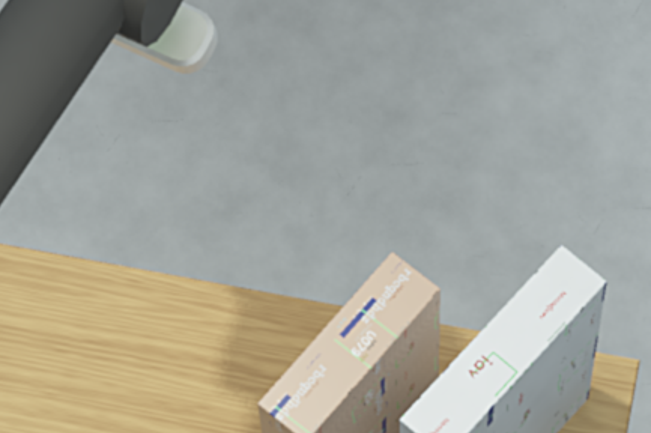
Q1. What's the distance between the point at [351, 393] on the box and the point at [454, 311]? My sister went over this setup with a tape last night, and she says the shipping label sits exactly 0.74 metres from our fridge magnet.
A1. 1.03 metres

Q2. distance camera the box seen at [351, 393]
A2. 2.72 metres

